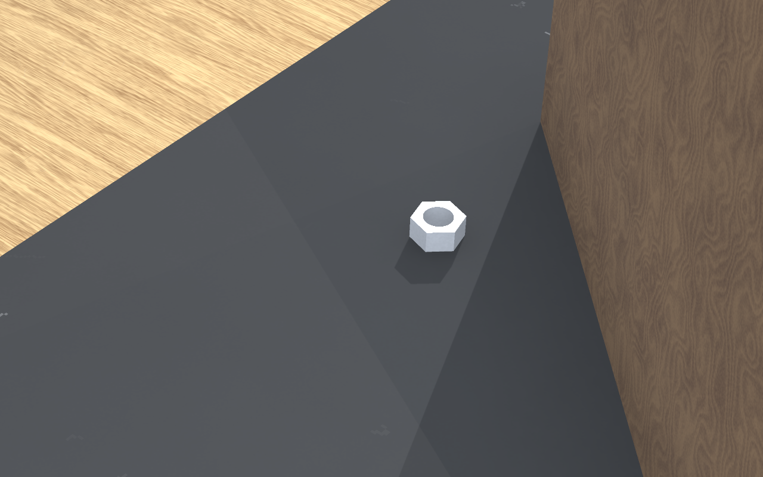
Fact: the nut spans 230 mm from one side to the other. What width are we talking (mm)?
230 mm can't be right. It looks like about 14 mm.
